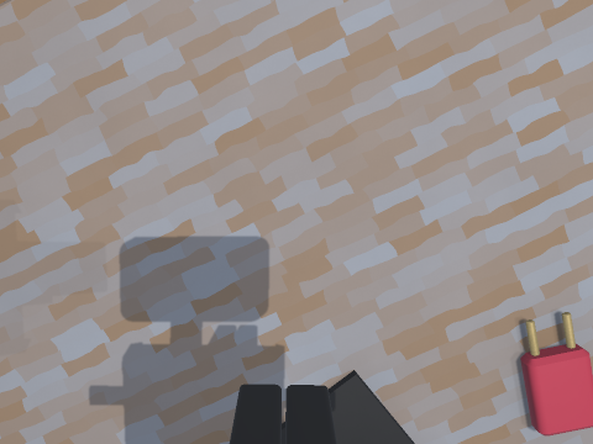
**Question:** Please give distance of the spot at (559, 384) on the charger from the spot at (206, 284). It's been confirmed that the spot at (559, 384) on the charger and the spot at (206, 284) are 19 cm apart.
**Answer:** 19 cm.

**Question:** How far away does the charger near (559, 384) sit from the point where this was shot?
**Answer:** 29.3 cm.

